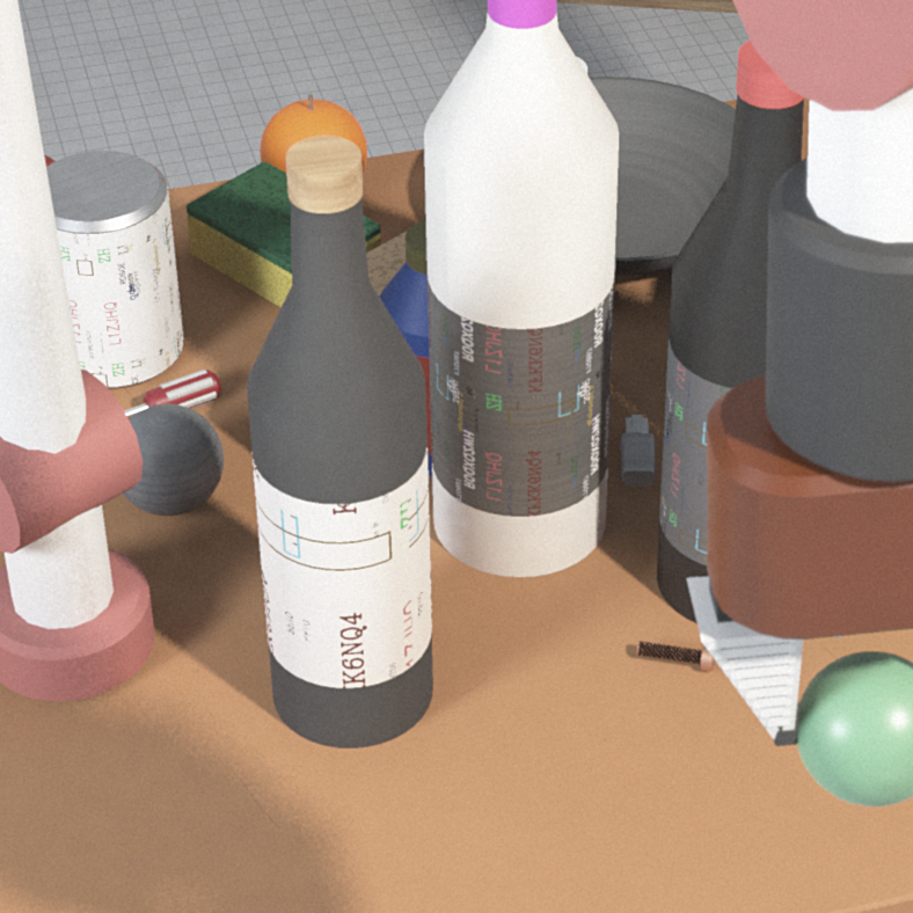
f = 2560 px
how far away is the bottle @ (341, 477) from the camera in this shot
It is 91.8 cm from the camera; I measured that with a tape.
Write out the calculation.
Depth = 91.8 cm (from the question)
No estimate is needed, so the answer is 91.8 cm.
